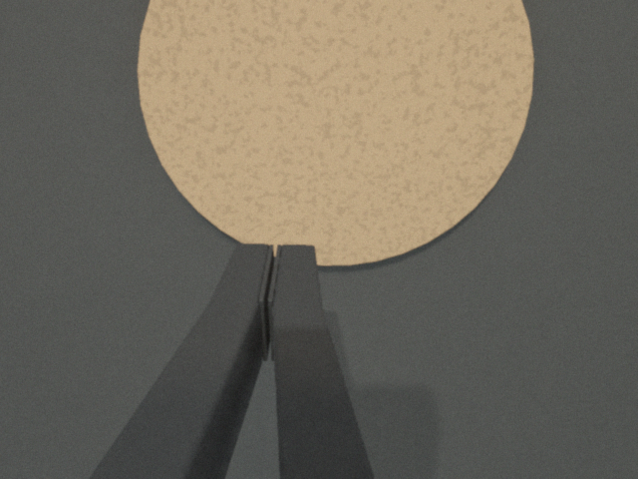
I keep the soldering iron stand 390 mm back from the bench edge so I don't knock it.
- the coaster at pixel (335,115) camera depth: 115 mm.
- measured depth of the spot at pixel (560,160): 124 mm.
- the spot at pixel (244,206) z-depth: 131 mm.
